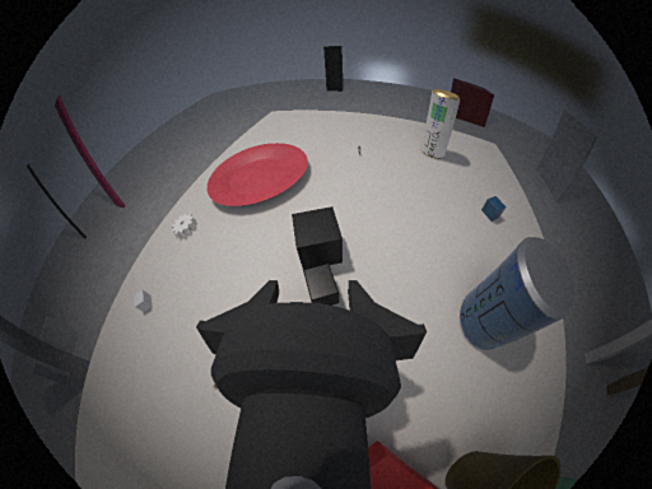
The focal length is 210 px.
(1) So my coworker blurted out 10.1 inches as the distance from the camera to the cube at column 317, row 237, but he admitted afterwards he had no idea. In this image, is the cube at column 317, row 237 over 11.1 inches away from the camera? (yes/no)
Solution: no
